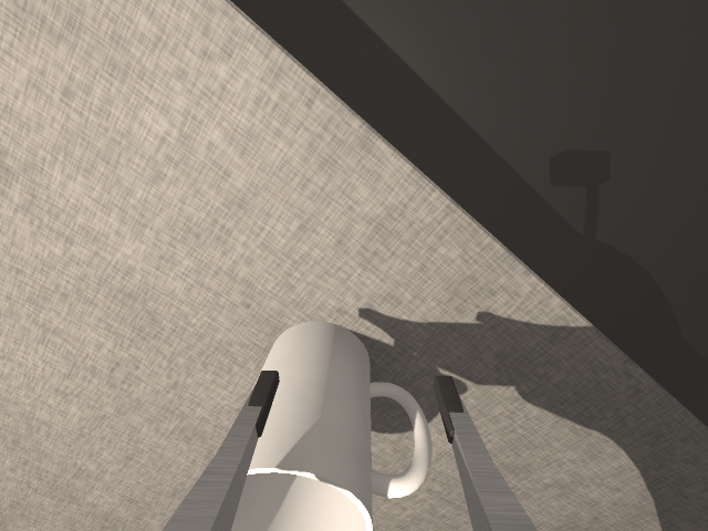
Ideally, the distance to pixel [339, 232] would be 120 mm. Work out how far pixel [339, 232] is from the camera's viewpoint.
199 mm
